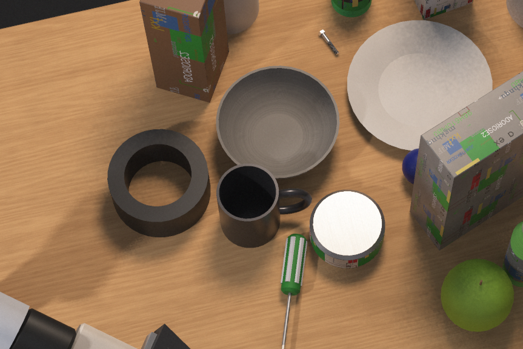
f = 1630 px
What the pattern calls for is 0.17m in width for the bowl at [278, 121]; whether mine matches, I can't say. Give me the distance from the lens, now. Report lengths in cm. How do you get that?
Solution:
Physical span ≈ 13.9 cm
Edges: (221, 99), (334, 141)
Apparent span = √((334 - 221)² + (141 - 99)²) = 121 px
Distance from the camera = focal length · physical span / apparent span = 1630 · 13.9 / 121 = 187.2 cm
